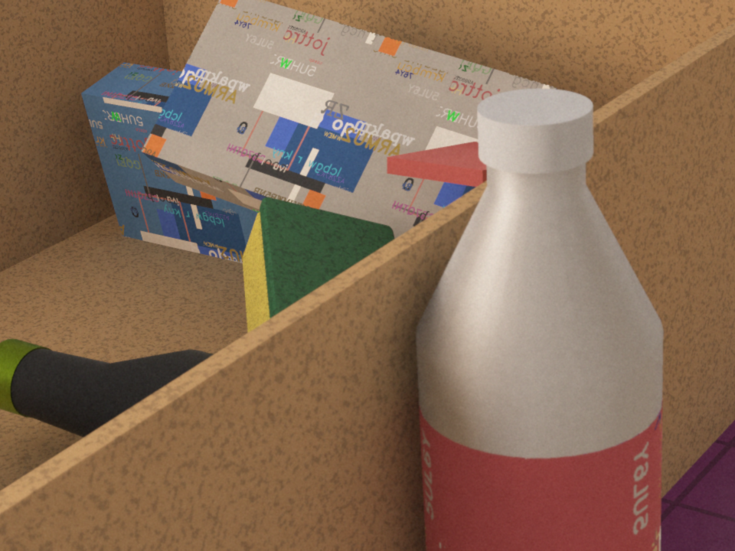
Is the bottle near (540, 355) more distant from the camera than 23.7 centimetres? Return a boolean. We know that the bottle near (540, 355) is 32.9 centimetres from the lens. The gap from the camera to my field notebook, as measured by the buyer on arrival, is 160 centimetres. True
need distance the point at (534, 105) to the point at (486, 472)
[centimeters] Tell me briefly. Straight line: 7.2 centimetres.
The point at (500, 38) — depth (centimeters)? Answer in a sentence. The depth is 63.3 centimetres.
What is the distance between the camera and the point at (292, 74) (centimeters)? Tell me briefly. 58 centimetres.
